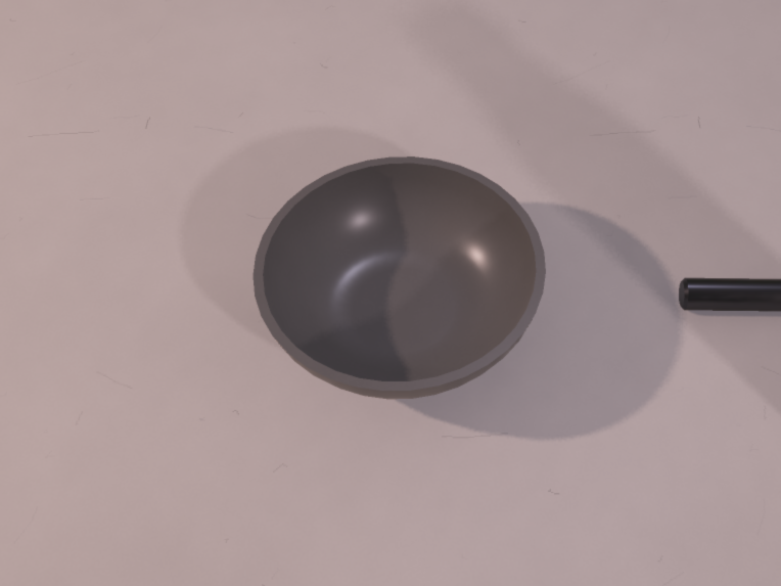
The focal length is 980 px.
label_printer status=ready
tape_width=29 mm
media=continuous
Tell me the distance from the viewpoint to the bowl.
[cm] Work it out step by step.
Real span ≈ 8.8 cm
Endpoints: (254, 277), (544, 277)
Span in pixels = 544 − 254 = 290 px
Distance = focal length × real span ÷ span in pixels = 980 × 8.8 ÷ 290 = 29.7 cm
